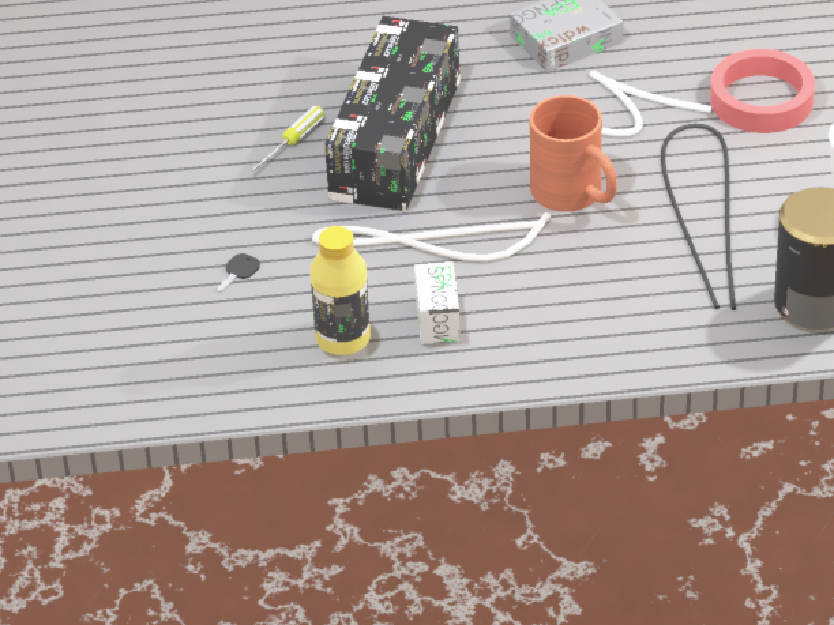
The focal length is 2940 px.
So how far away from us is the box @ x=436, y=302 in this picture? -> Approximately 2.57 meters
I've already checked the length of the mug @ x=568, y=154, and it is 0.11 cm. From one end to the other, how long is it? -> 0.11 cm can't be right. It looks like about 0.11 meters.
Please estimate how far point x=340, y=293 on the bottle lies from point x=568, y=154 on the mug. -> Approximately 0.27 meters
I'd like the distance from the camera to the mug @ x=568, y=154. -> Approximately 2.67 meters
